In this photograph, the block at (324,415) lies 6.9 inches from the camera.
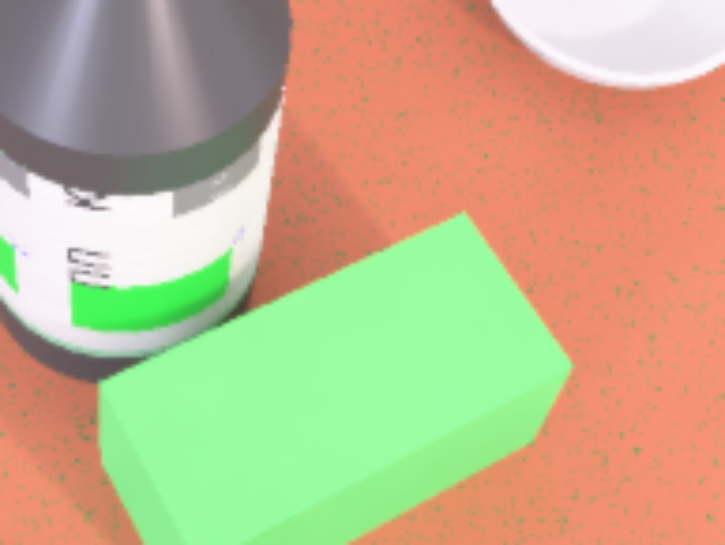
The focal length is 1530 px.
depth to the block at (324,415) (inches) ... 6.9
